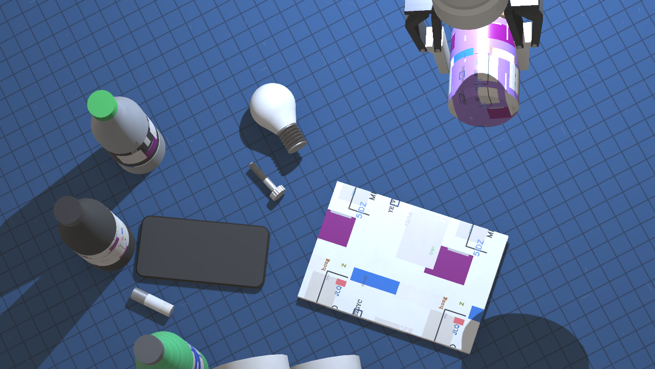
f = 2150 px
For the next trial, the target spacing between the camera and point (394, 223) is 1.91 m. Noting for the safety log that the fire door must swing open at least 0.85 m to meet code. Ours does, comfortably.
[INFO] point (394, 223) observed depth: 2.46 m
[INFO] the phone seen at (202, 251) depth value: 2.47 m
